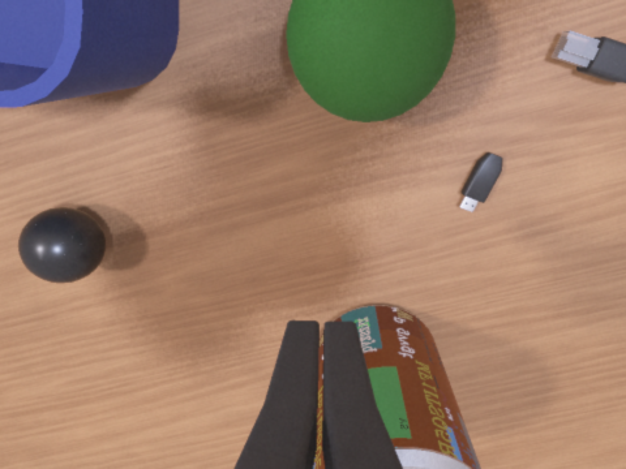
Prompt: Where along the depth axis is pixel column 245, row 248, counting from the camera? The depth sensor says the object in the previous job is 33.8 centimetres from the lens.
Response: 25.2 centimetres.

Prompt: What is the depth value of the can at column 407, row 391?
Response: 19.2 centimetres.

